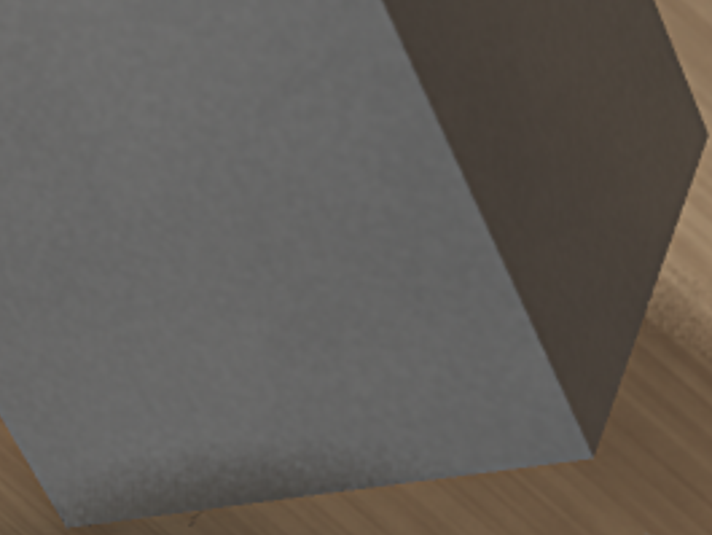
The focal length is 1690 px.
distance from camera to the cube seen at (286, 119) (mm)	96
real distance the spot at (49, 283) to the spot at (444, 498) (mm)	64
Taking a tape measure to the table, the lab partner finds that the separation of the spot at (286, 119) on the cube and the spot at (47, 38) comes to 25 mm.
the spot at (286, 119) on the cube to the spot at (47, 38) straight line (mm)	25
